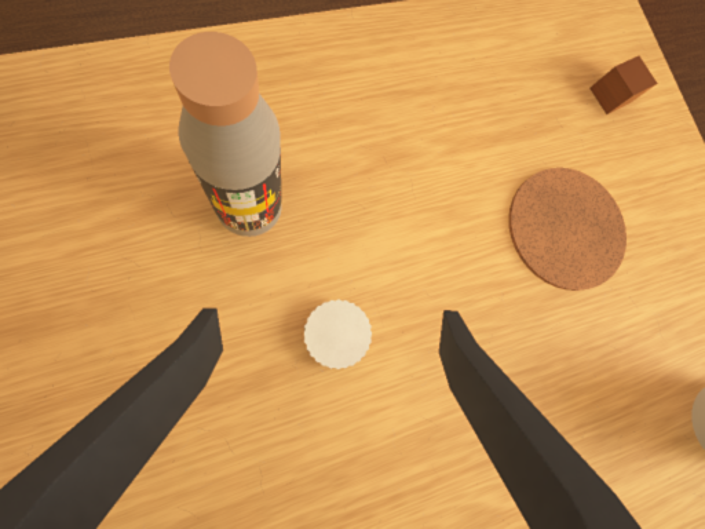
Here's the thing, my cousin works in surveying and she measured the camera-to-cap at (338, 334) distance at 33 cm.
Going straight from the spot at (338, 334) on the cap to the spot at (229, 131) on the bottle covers 19 cm.
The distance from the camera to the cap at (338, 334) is 33 cm.
